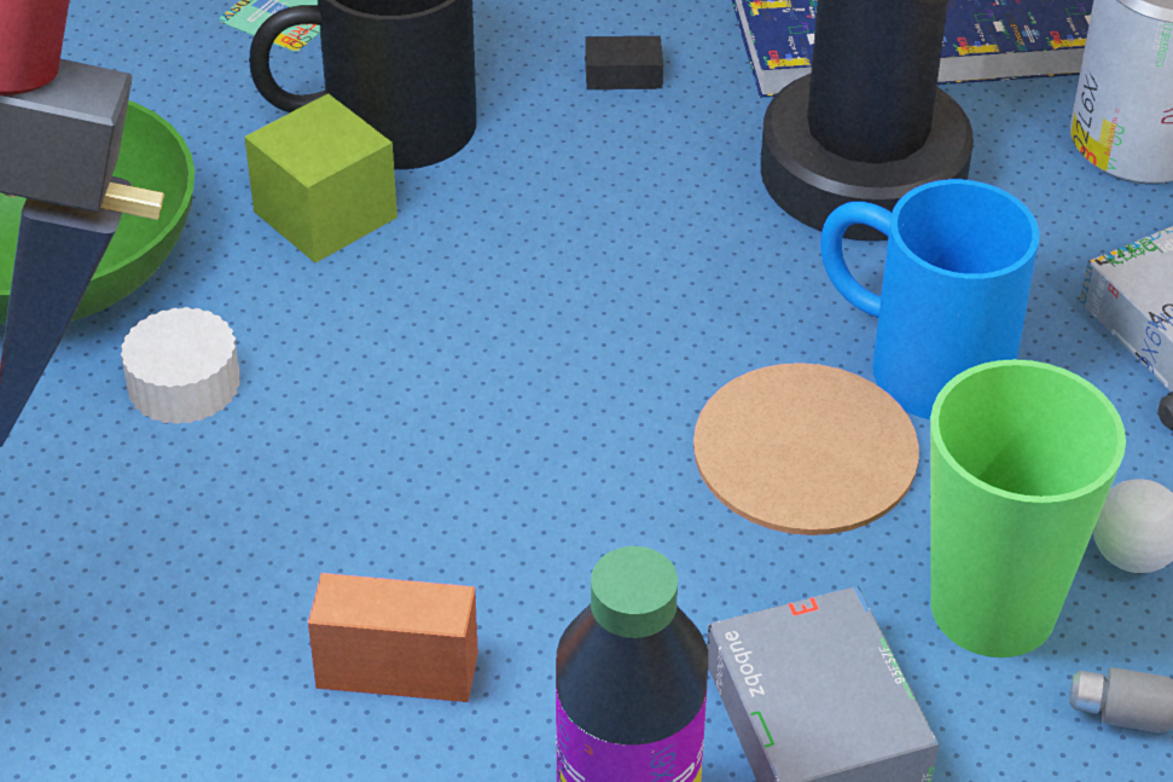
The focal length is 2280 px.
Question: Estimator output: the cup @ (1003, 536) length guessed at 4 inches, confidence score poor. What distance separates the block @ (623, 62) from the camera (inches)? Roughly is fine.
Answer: 47 inches

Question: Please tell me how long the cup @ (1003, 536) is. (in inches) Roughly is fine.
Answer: 5 inches

